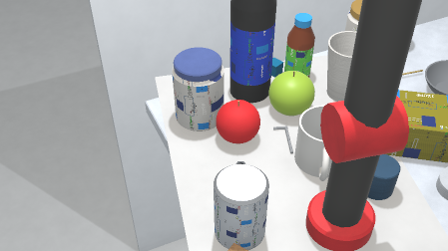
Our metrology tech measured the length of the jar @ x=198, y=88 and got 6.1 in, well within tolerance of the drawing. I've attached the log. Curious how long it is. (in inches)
6.1
